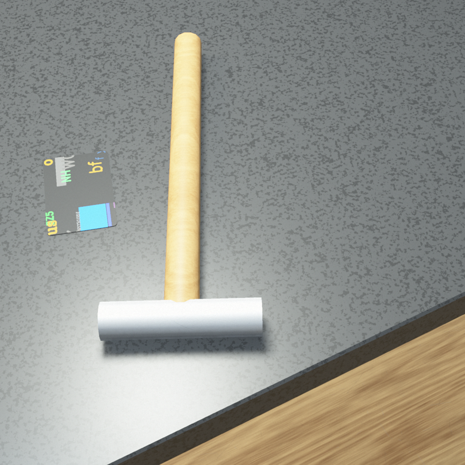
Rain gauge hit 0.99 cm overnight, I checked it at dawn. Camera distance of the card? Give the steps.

Actual span ≈ 5.4 cm
Opposite edges: (45, 197), (112, 188)
Apparent span = √((112 − 45)² + (197 − 188)²) = 68 px
Focal length ≈ 870 px
Depth = focal length × actual span / apparent span = 870 × 5.4 / 68 = 69.1 cm
